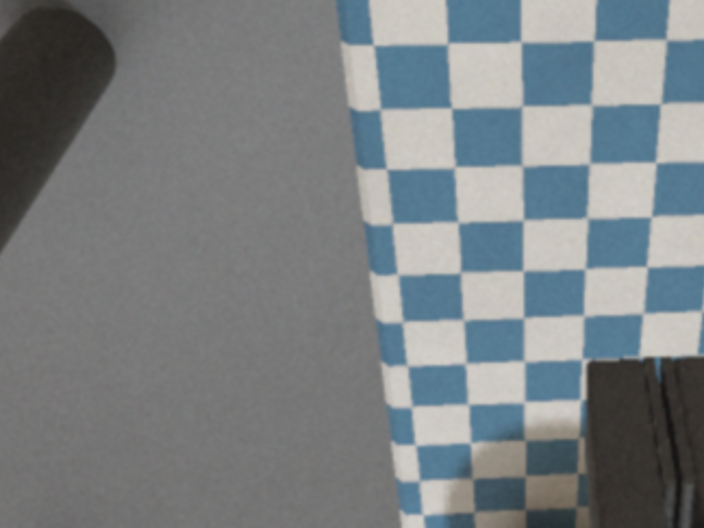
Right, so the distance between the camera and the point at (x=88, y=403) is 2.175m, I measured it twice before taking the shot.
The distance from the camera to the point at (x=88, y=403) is 2.175m.
